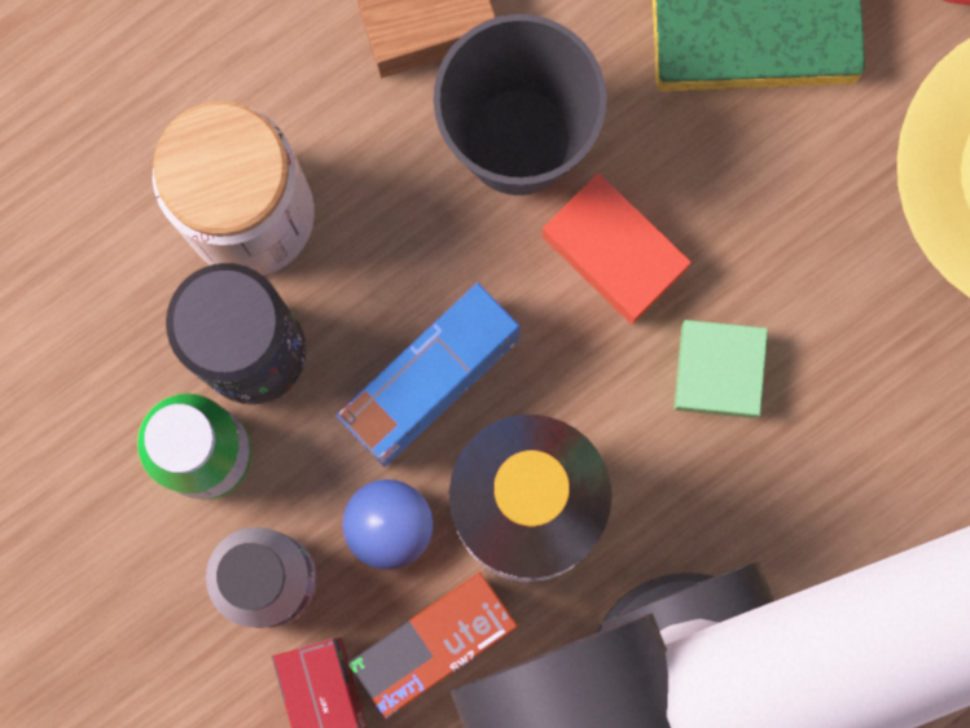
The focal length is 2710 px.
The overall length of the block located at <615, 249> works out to 6.1 cm.
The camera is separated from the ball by 127 cm.
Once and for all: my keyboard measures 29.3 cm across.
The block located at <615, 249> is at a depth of 129.3 cm.
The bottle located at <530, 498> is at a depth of 109.4 cm.
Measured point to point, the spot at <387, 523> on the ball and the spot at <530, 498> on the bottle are 18.7 cm apart.
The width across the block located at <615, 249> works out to 4.1 cm.
